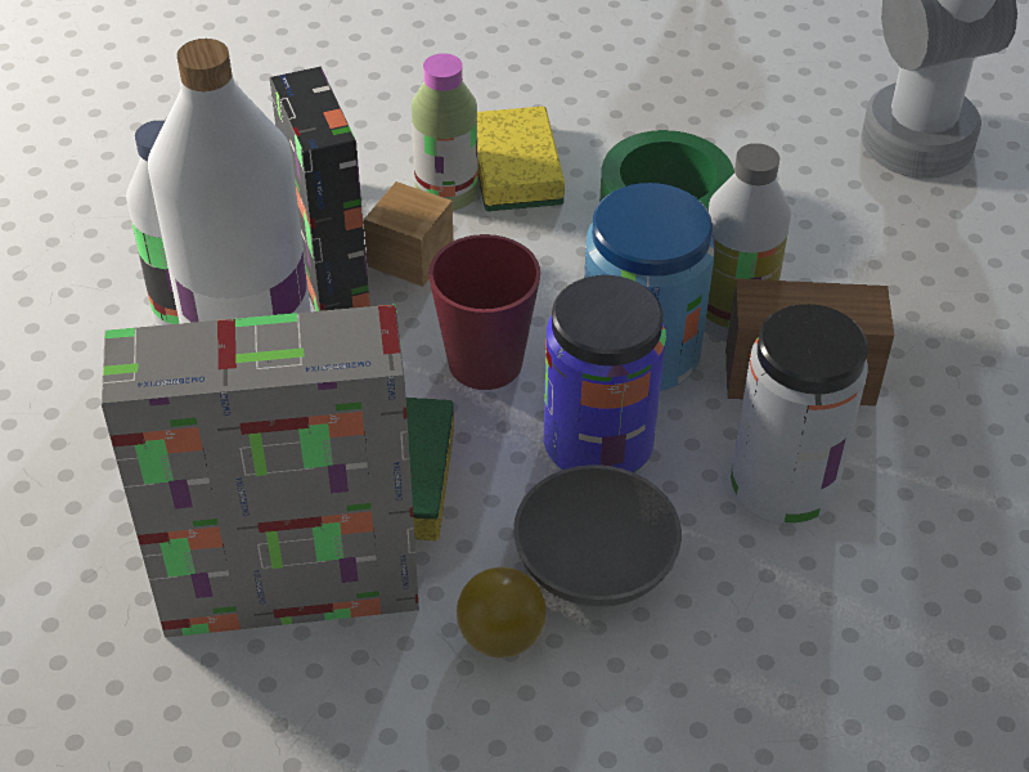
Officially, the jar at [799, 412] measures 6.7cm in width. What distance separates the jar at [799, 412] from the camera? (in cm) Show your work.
Physical span: about 6.7 cm (from the question)
Endpoints: (742, 402), (853, 424)
Span in pixels = sqrt((853 - 742)^2 + (424 - 402)^2) = 113 px
Focal length: about 1630 px
Depth = focal length * physical span / span in pixels = 1630 * 6.7 / 113 = 96.6 cm
